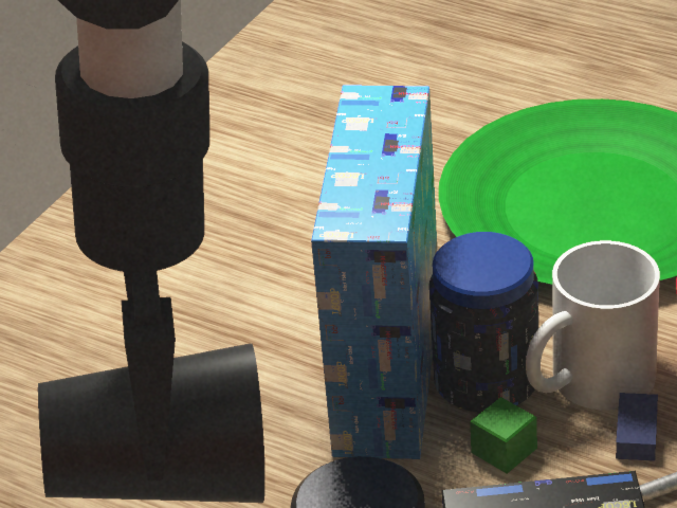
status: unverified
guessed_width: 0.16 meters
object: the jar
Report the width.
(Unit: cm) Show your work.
Depth ~ 138.6 cm
Edge pixels: (431, 322), (537, 322)
Span in pixels = 537 - 431 = 106 px
Focal length ~ 2080 px
Actual span = depth * span in pixels / focal length = 138.6 * 106 / 2080 = 7.1 cm
